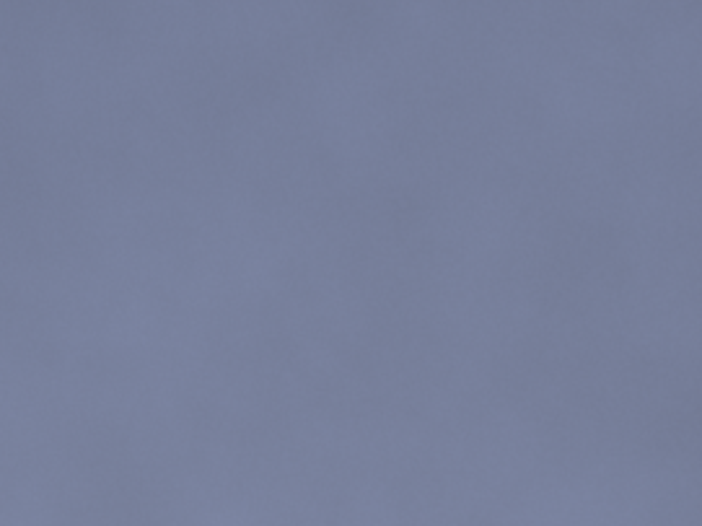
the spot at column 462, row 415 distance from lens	25.2 centimetres
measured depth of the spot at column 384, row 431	25.6 centimetres
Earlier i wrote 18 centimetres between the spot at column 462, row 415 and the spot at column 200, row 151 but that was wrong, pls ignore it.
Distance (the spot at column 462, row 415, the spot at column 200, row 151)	6.7 centimetres
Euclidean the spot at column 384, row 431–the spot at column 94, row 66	8.4 centimetres
